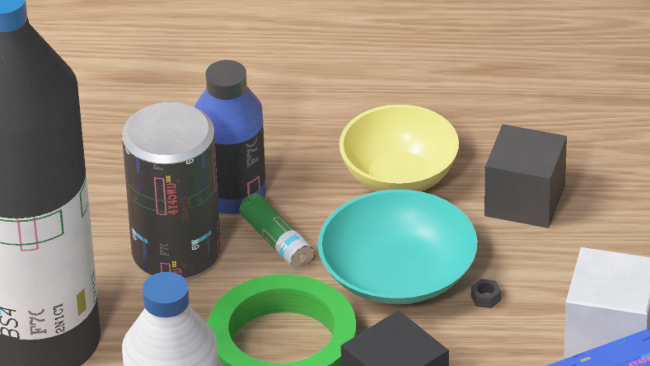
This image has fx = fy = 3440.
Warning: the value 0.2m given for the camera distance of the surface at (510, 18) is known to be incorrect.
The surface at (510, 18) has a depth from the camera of 2.7m.
